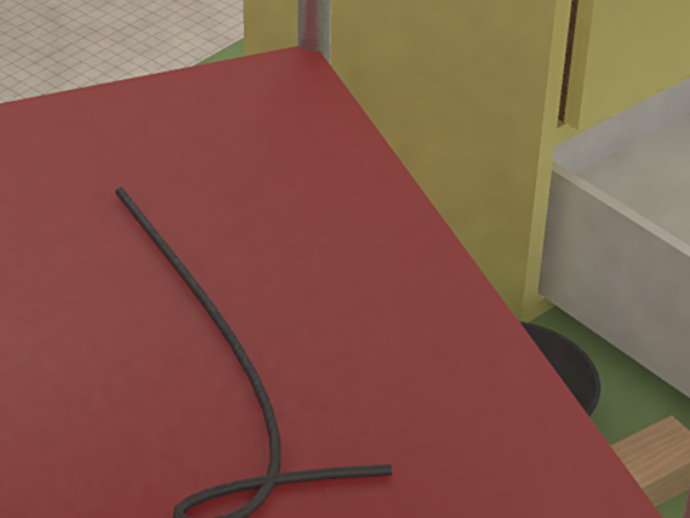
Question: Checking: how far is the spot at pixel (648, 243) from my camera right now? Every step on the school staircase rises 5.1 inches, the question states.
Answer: Looks like 43.1 inches.

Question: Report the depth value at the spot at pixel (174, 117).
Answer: 32.6 inches from the camera.

